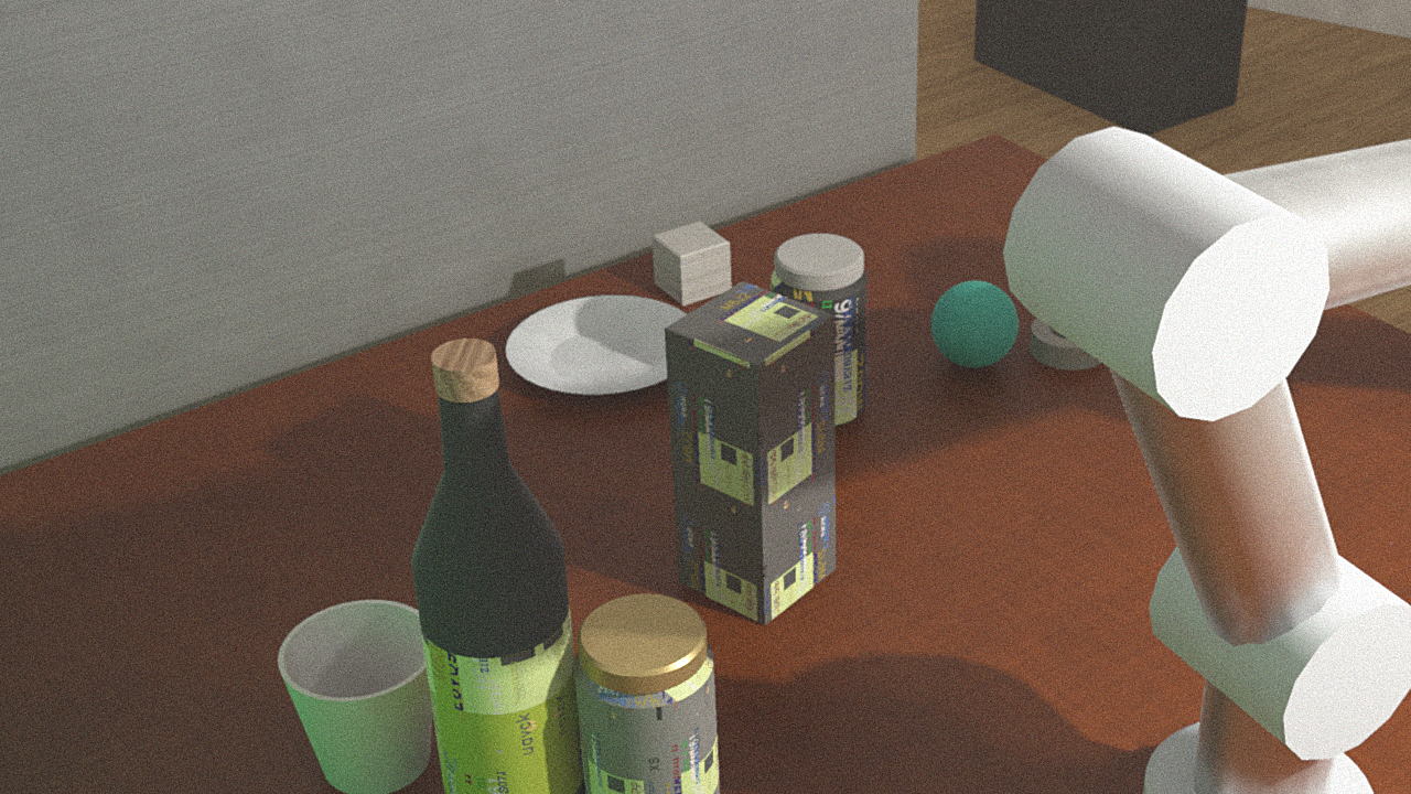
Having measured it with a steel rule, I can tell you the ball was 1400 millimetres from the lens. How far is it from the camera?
1400 millimetres
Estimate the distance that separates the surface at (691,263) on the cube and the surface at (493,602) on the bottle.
639 millimetres
